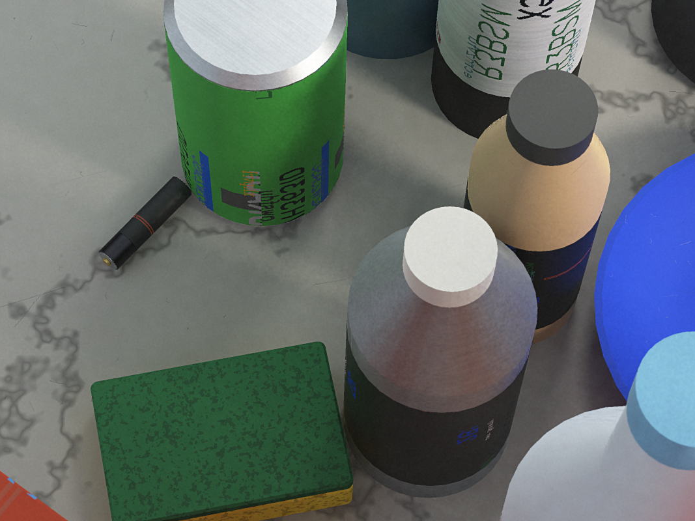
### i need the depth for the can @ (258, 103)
76.9 cm

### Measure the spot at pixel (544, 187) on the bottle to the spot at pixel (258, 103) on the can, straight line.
10.8 cm

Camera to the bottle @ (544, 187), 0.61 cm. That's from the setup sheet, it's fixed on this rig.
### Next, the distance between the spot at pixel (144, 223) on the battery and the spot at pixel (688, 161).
21.7 cm

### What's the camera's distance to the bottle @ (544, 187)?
I think there's been a mix-up: it looks like 73.8 cm, not 0.61 cm.

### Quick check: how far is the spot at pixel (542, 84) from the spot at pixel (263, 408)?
17.3 cm

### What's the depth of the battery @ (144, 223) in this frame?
85.8 cm

